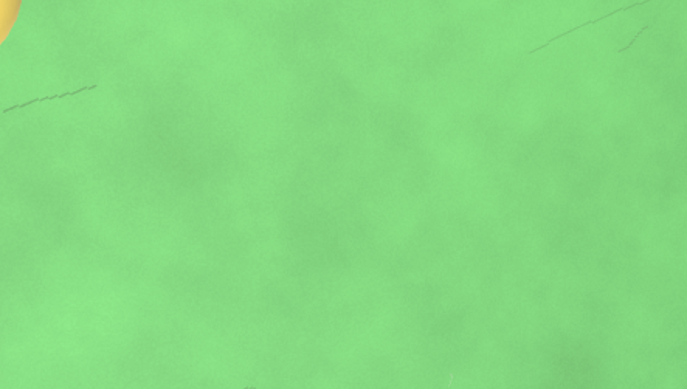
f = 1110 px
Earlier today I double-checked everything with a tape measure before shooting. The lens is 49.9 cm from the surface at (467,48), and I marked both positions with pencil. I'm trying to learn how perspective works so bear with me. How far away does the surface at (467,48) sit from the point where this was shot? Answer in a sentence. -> The z-distance from the camera to the surface at (467,48) is 49.9 cm.
